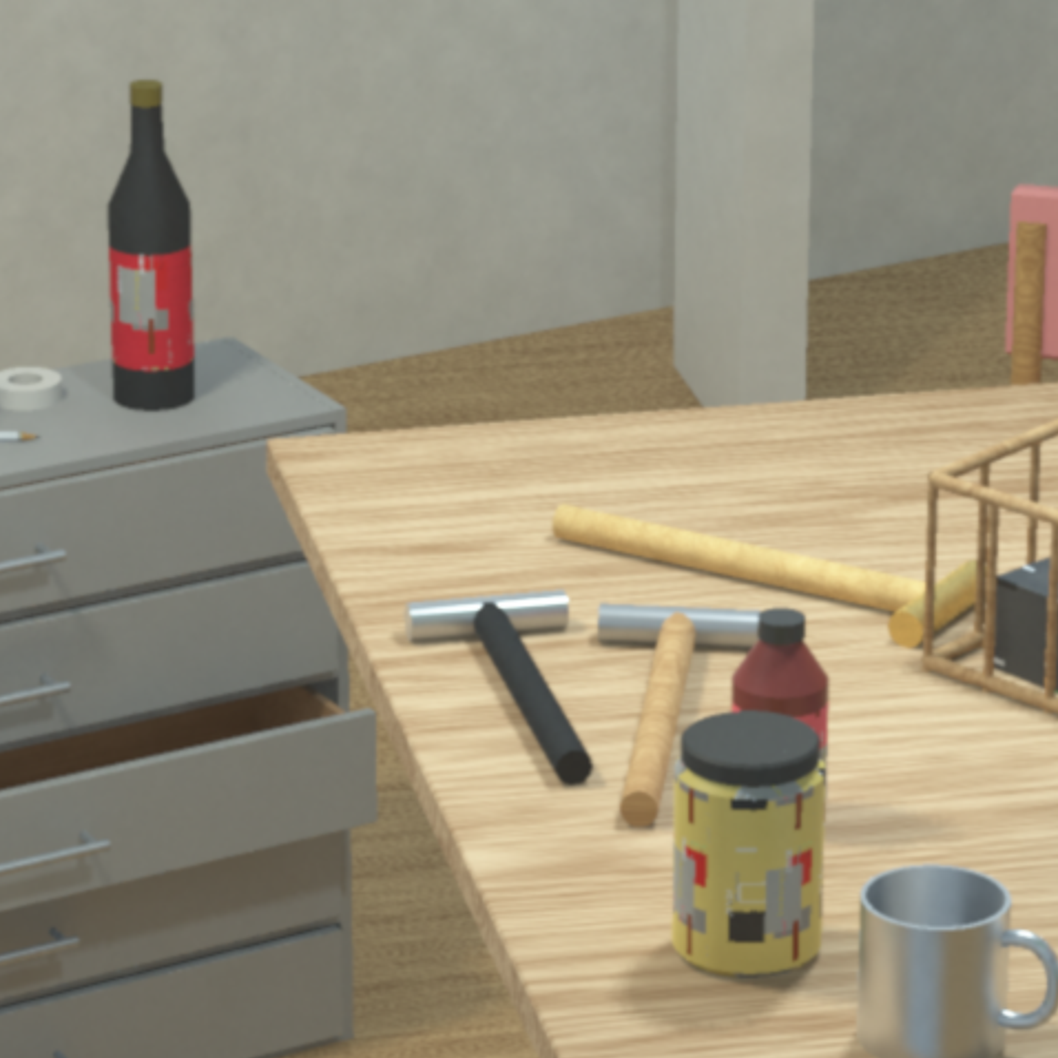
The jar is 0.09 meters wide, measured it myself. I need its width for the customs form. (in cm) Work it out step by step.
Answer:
True size = 9.0 cm (from the question)
No estimate is needed, so the answer is 9.0 cm.
